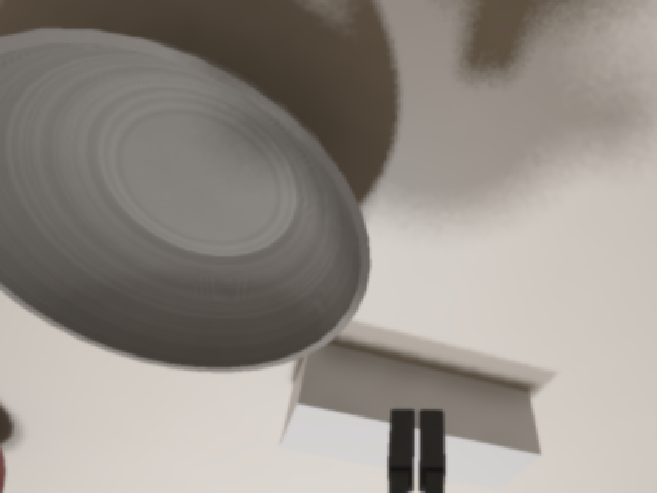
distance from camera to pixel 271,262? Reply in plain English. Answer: That's 20.1 cm.
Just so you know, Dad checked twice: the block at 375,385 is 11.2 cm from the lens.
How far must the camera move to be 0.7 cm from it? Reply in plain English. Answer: That would be 10.5 cm.
